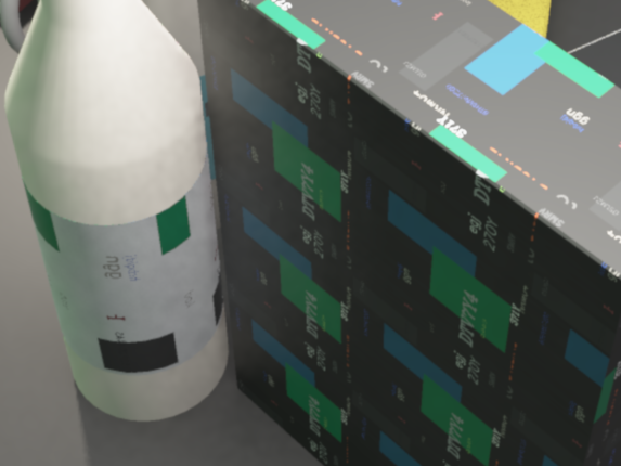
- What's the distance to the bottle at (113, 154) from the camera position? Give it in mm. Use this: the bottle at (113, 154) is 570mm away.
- 570mm
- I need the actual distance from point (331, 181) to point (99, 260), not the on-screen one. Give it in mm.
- About 132mm
